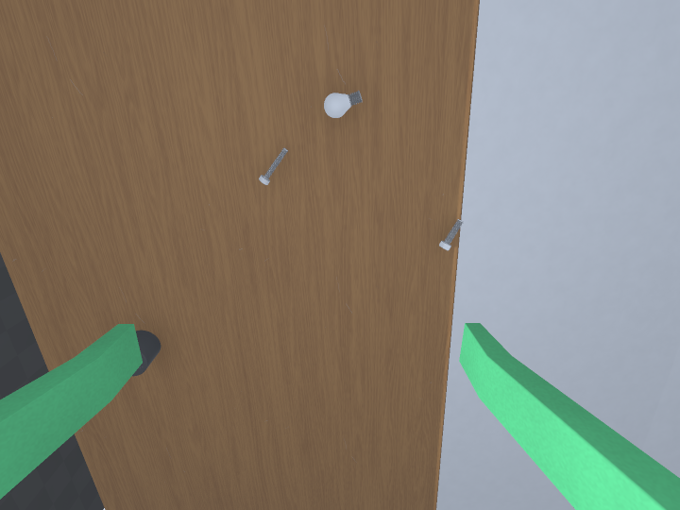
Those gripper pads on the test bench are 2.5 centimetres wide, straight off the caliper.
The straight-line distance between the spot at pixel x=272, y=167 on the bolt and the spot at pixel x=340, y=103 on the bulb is 9.6 centimetres.
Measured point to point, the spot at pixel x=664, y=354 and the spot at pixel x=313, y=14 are 203.7 centimetres apart.
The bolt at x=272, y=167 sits 37 centimetres from the camera.
